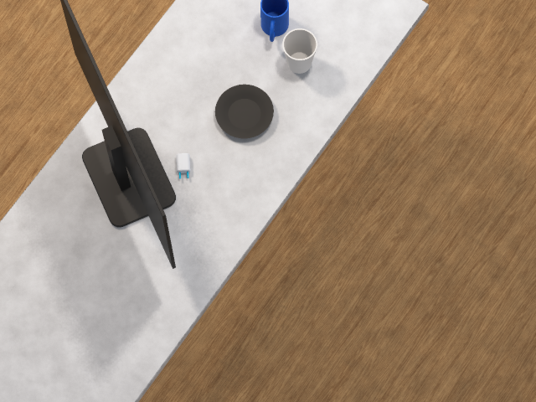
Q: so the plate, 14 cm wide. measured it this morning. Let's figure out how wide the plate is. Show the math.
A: Real span = 14.0 cm, as given
So the width is 14.0 cm.
